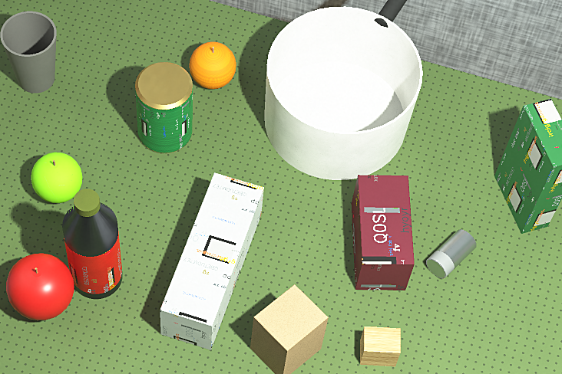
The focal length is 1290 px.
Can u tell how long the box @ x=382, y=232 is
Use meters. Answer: around 0.15 m
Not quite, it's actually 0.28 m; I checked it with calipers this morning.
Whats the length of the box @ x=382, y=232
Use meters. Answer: 0.28 m
